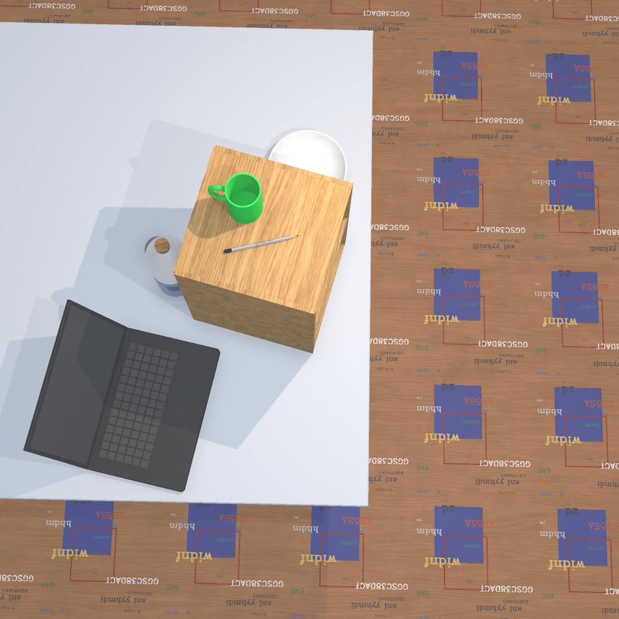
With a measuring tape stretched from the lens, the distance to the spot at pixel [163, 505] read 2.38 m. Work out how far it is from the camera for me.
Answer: 2.38 m
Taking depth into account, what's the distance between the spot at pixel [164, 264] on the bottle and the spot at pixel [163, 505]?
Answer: 0.77 m
